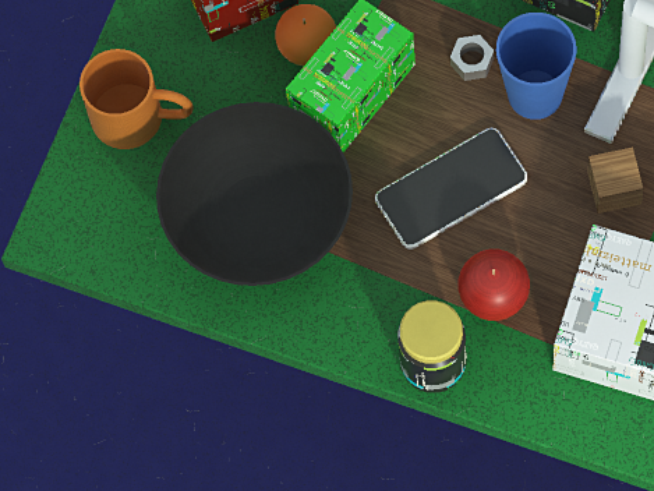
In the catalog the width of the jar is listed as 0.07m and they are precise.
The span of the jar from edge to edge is 0.07m.
